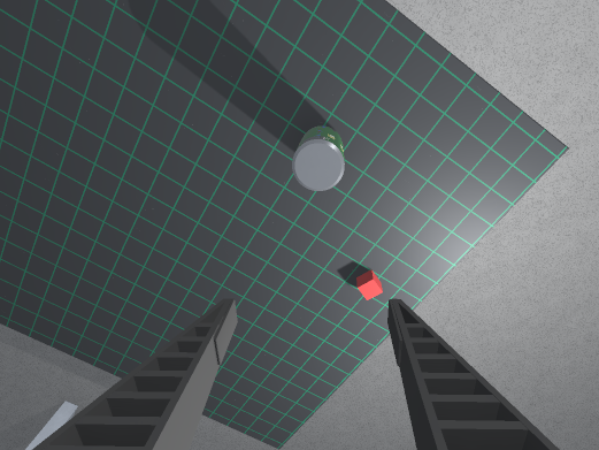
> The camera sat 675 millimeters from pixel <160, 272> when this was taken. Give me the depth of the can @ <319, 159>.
around 432 millimeters
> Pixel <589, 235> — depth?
around 1253 millimeters
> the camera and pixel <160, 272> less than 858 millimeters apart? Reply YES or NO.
YES
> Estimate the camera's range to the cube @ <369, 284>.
around 603 millimeters
